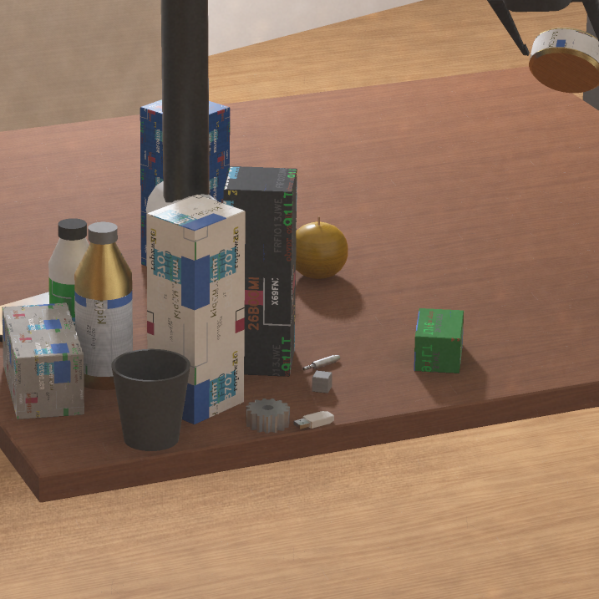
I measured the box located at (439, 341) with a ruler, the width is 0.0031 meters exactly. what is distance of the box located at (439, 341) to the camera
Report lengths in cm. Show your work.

0.0031 meters can't be right, so I'll go by the picture.
Real span ≈ 4.9 cm
Edge pixels: (415, 339), (462, 341)
Apparent span = √((462 − 415)² + (341 − 339)²) = 47 px
Focal length ≈ 2970 px
Distance from the camera = focal length × real span / apparent span = 2970 × 4.9 / 47 = 309.6 cm
